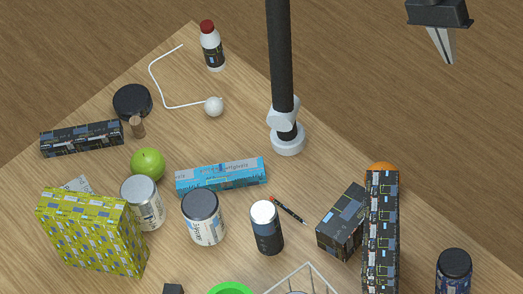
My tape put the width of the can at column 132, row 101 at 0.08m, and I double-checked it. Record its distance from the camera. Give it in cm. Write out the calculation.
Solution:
Actual span = 8.0 cm (from the question)
Opposite edges: (114, 108), (151, 96)
Span in the image = √((151 − 114)² + (108 − 96)²) = 39 px
Focal length ≈ 1010 px
Distance from the camera = focal length × actual span ÷ span in the image = 1010 × 8.0 ÷ 39 = 207.2 cm
